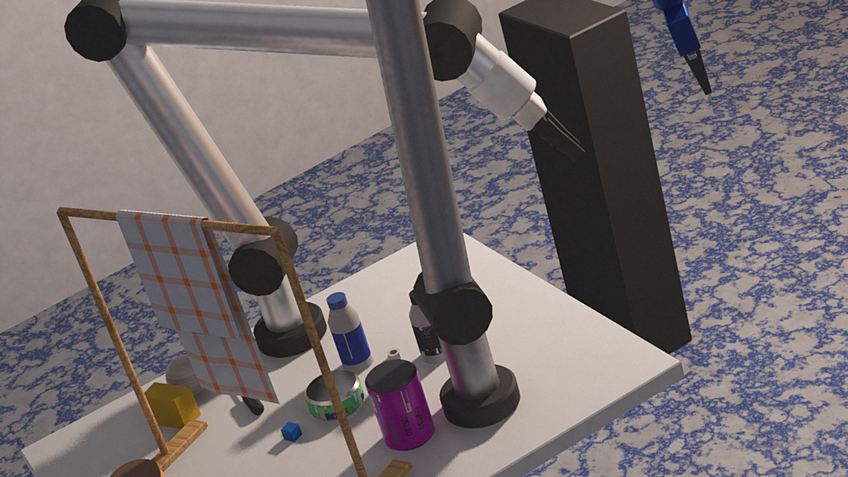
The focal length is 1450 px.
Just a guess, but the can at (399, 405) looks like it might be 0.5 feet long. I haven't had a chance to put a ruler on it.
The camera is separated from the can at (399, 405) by 6.5 feet.
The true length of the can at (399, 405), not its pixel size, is 0.4 feet.
